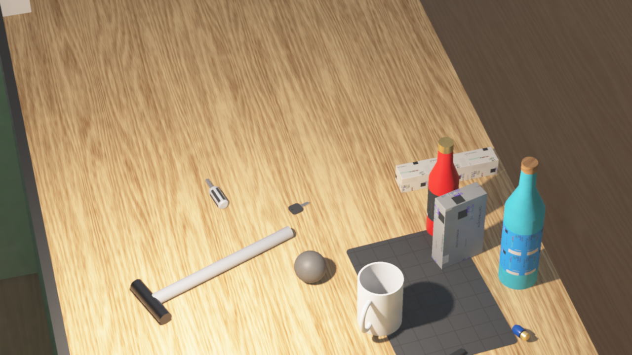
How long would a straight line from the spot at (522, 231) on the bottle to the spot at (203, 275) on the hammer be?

0.62 m

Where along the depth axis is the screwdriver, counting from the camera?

3.37 m

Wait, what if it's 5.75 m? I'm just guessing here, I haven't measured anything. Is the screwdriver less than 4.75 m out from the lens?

yes

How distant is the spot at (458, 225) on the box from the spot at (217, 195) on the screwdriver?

0.51 m

